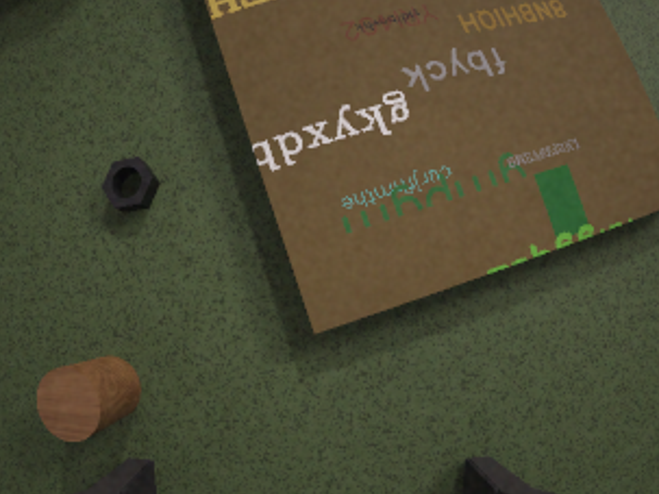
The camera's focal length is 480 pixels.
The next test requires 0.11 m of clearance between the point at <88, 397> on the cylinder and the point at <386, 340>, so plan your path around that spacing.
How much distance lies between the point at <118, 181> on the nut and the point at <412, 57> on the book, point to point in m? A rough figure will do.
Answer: 0.1 m
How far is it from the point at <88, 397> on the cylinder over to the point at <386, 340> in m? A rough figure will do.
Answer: 0.09 m
